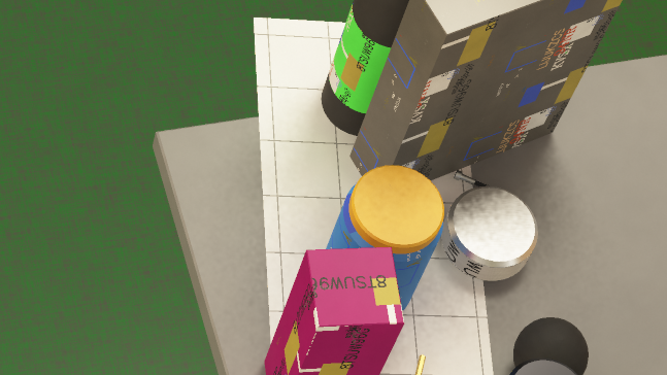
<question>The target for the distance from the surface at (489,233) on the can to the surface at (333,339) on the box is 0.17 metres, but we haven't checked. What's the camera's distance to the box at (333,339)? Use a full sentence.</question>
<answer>The distance from the camera to the box at (333,339) is 1.73 metres.</answer>
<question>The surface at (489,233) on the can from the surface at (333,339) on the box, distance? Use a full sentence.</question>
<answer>The 3D distance between the surface at (489,233) on the can and the surface at (333,339) on the box comes to 0.3 metres.</answer>
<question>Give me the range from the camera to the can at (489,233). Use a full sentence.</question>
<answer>In camera coordinates, the can at (489,233) has a depth of 1.98 metres.</answer>
